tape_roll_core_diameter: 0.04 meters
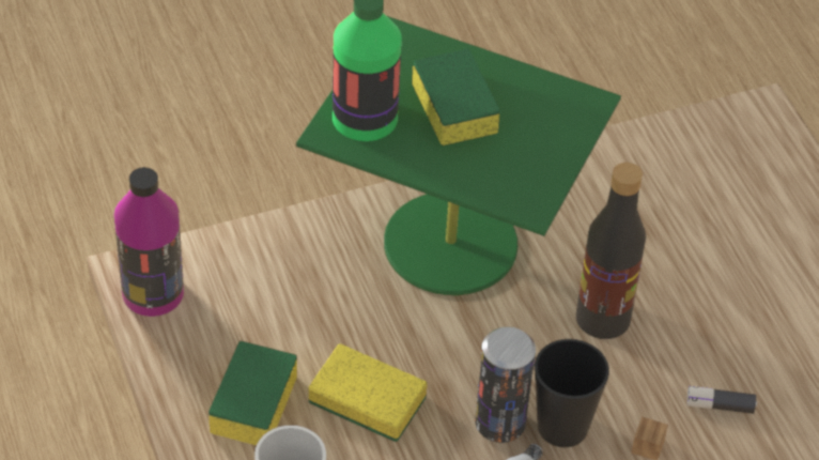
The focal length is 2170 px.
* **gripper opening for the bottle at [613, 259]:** 0.06 meters.
